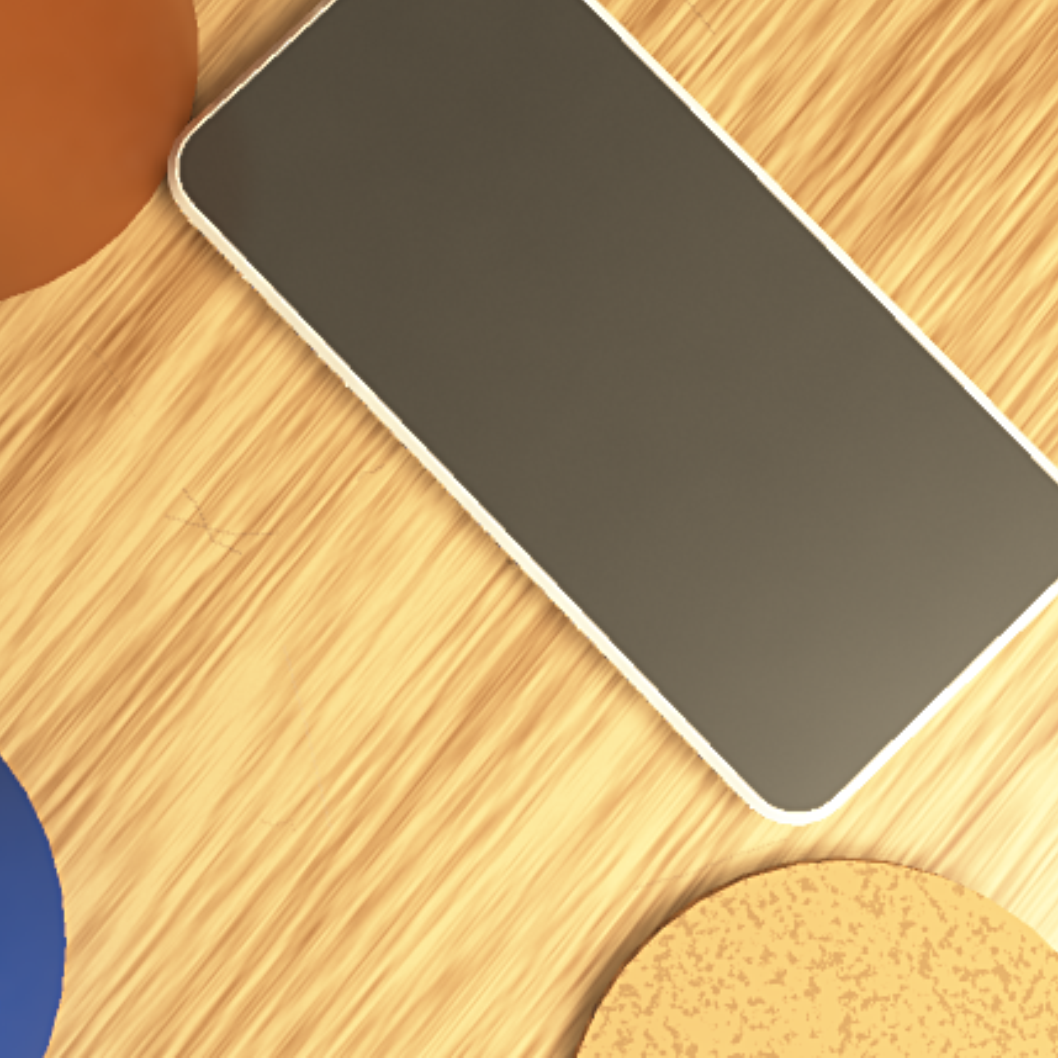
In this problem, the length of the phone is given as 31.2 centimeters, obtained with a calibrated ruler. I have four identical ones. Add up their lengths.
It works out to 124.8 centimeters.
